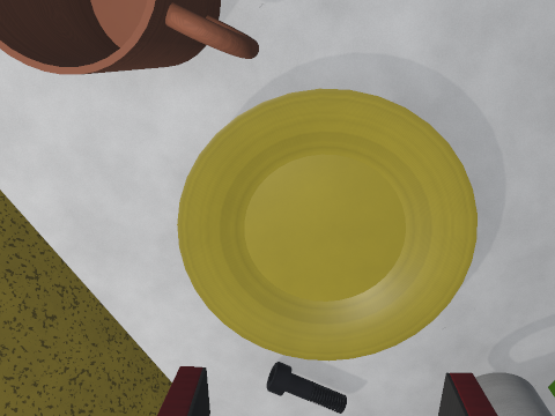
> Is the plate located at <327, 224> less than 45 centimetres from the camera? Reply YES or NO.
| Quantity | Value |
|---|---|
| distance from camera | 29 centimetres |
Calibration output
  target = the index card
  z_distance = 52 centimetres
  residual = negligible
YES
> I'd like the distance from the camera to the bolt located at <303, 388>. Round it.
33 centimetres from the camera.
